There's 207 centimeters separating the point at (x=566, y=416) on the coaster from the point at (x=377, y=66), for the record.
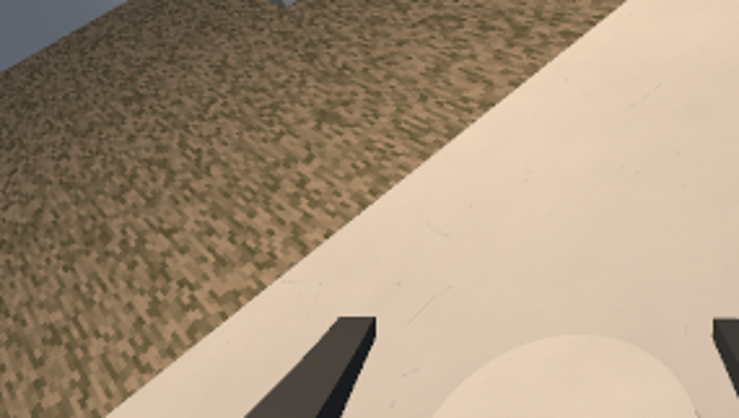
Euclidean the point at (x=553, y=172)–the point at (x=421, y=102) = 171 centimeters.
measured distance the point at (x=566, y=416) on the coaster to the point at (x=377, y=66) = 207 centimeters.
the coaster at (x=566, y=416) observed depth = 21 centimeters.
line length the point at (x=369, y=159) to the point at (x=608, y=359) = 168 centimeters.
